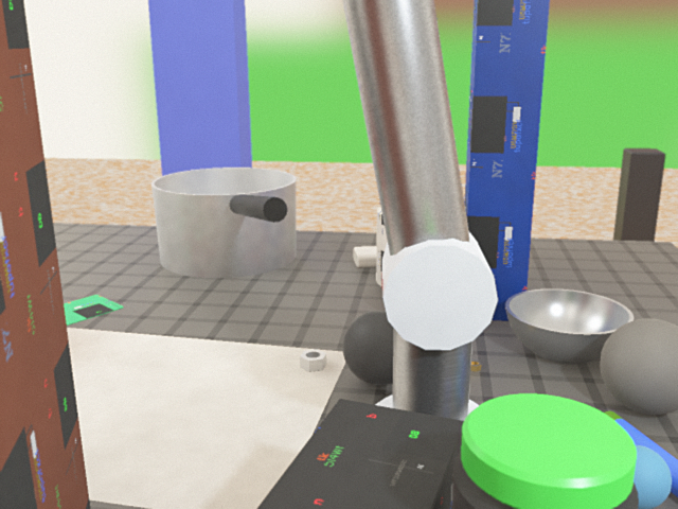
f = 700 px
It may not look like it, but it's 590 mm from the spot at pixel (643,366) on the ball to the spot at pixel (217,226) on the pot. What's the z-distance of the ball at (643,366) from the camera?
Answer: 593 mm from the camera.
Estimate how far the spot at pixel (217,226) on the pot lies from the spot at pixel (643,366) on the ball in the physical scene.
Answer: It's 590 mm.
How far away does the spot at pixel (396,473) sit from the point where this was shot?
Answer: Depth: 386 mm.
